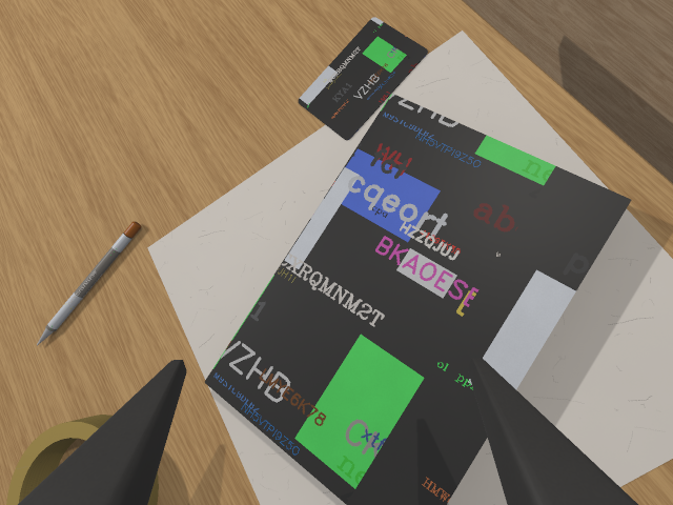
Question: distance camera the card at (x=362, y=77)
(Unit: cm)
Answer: 28.3 cm.

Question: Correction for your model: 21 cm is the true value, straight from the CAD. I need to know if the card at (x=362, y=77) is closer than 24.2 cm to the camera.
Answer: Yes.

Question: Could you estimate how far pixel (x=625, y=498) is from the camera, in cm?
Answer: 7.1 cm.

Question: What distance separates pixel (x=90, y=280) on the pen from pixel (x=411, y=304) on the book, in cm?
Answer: 17.9 cm.

